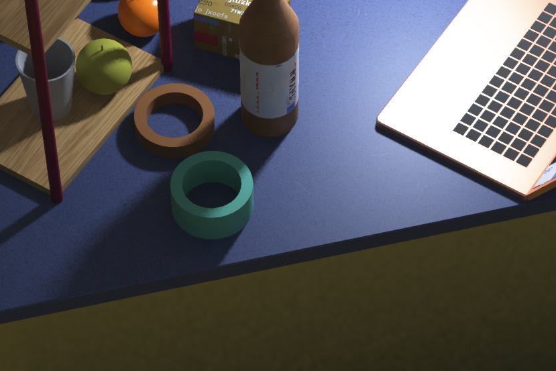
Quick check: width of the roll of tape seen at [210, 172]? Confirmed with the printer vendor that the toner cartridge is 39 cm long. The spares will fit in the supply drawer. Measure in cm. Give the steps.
Depth ≈ 294.4 cm
Edges: (171, 195), (253, 195)
Apparent size = 253 - 171 = 82 px
Focal length ≈ 2320 px
Real size = depth · apparent size / focal length = 294.4 · 82 / 2320 = 10.4 cm
